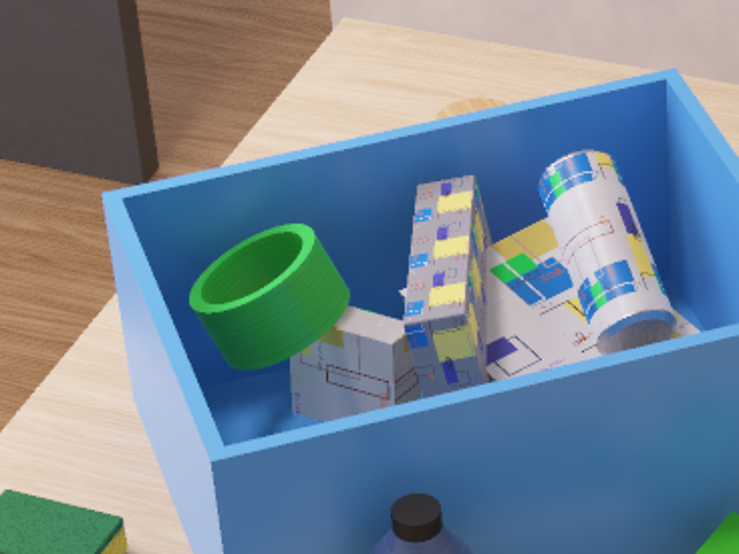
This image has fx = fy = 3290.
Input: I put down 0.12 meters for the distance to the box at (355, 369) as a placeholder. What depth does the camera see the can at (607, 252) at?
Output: about 2.06 meters
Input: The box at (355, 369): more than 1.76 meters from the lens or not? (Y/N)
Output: Y
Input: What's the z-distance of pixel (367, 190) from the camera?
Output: about 2.21 meters
